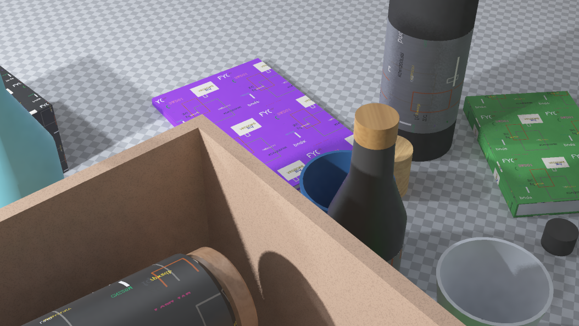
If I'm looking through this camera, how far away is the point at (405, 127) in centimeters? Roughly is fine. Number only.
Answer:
78
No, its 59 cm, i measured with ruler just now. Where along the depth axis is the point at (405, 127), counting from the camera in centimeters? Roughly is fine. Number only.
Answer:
59
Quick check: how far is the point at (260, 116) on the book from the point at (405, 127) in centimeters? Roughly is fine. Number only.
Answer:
13
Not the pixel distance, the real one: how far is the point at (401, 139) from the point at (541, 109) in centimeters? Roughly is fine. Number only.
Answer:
16
